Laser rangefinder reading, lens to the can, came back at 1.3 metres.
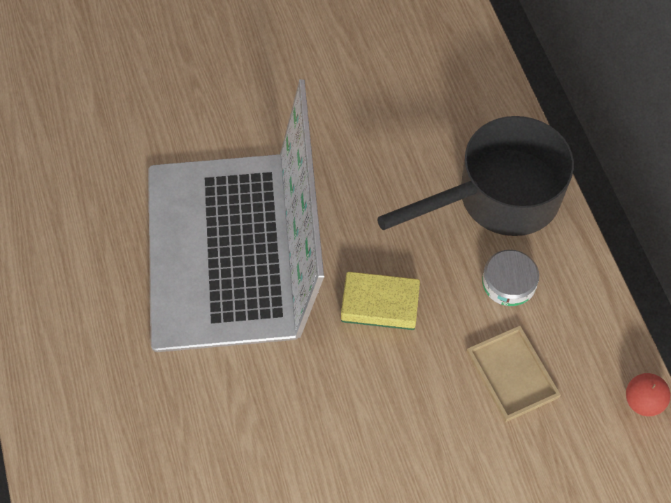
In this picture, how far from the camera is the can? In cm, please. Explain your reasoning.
Depth ~ 130.0 cm (as stated)
So the depth is 130.0 cm.
